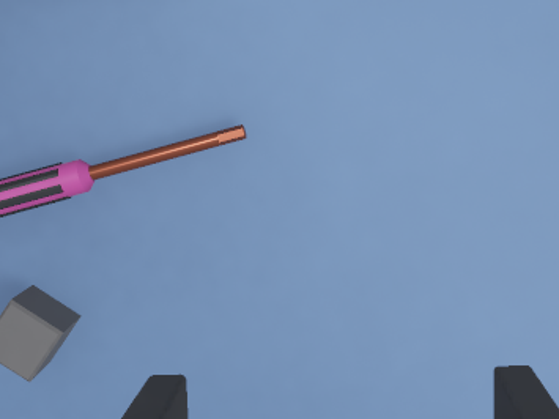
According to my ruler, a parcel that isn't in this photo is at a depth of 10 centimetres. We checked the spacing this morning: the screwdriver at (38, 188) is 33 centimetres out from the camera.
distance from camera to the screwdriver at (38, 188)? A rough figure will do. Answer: 33 centimetres
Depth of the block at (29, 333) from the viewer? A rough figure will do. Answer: 33 centimetres
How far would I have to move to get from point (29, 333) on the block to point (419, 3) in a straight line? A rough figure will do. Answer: 23 centimetres
